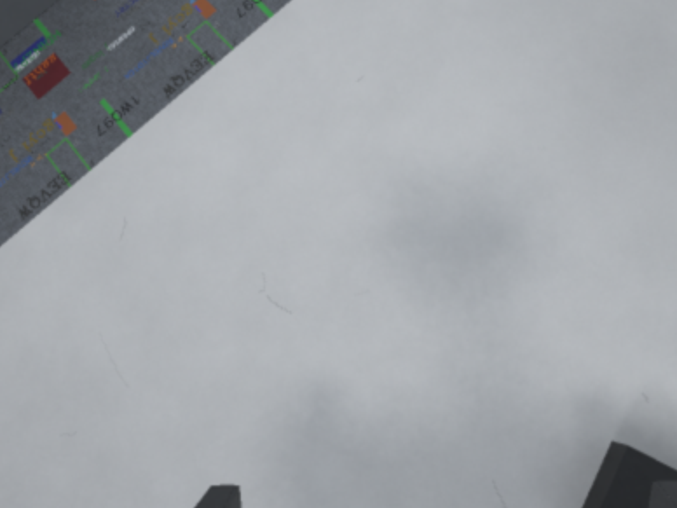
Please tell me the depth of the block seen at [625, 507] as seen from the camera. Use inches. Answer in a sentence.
Along the camera's viewing axis, the block seen at [625, 507] is 4.9 inches out.
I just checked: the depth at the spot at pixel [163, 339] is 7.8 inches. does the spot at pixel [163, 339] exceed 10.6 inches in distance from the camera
no
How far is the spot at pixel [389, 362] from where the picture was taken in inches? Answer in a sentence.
Relative to the camera, the spot at pixel [389, 362] sits at a depth of 6.8 inches.
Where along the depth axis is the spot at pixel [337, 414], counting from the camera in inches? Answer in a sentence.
Measured from the camera, the spot at pixel [337, 414] is 6.8 inches away.
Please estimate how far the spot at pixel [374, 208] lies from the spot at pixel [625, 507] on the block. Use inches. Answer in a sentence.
Taking depth into account, the spot at pixel [625, 507] on the block and the spot at pixel [374, 208] are 4.9 inches apart.
